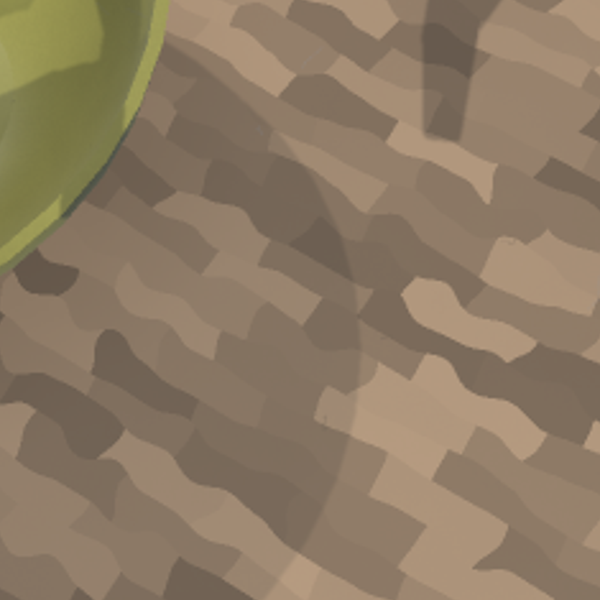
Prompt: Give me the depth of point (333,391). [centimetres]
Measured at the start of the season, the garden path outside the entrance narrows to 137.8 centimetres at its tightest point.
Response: Roughly 26.6 centimetres

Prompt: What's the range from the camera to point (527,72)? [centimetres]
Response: Roughly 28.8 centimetres

